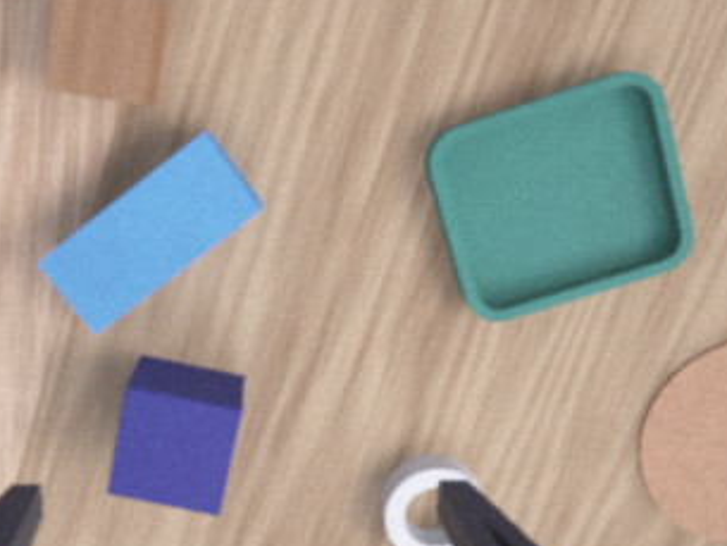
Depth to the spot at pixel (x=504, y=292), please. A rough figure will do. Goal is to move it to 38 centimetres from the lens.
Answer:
45 centimetres
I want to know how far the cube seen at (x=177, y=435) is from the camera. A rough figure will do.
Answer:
40 centimetres
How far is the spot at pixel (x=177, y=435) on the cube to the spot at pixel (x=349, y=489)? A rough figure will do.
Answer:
11 centimetres
